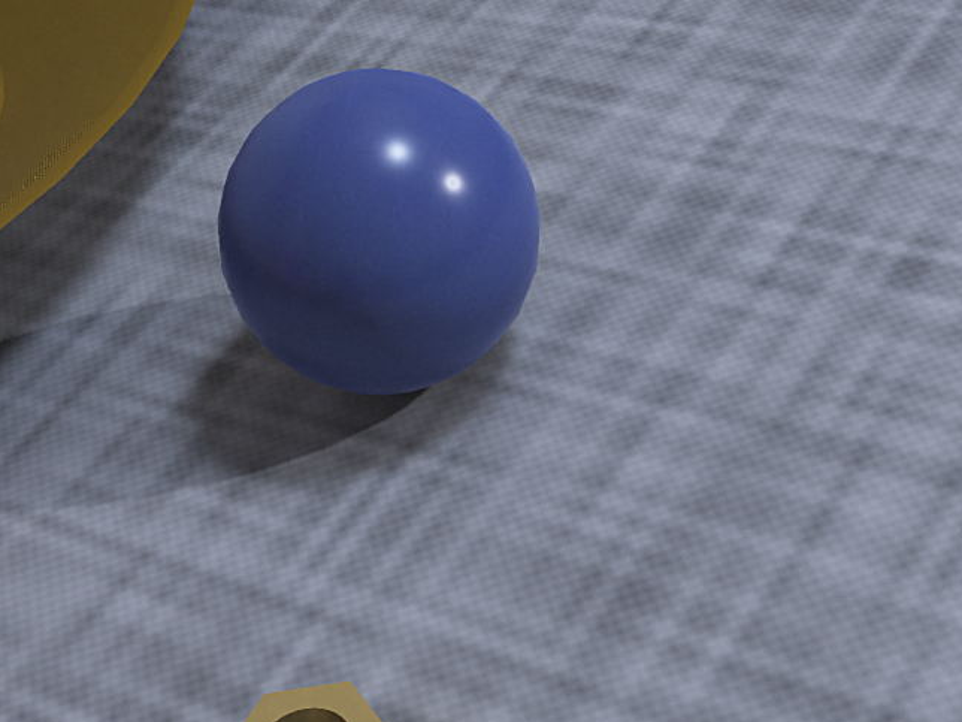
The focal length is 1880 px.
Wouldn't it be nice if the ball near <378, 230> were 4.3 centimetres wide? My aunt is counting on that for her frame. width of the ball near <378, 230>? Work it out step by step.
Depth ≈ 22.4 cm
Edge pixels: (218, 231), (538, 231)
Apparent size = 538 − 218 = 320 px
Physical size = depth × apparent size / focal length = 22.4 × 320 / 1880 = 3.8 cm
